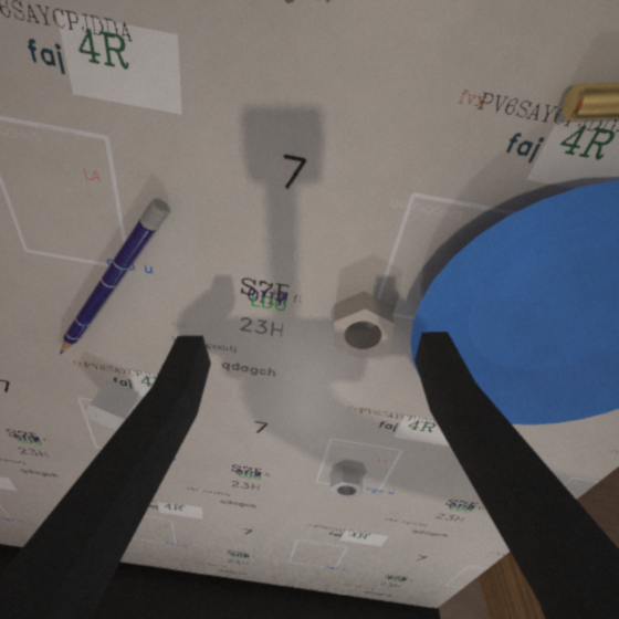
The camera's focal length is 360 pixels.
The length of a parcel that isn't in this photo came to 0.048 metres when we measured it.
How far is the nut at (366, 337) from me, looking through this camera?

About 0.216 metres.

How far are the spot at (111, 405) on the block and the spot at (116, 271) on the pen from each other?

approx 0.112 metres

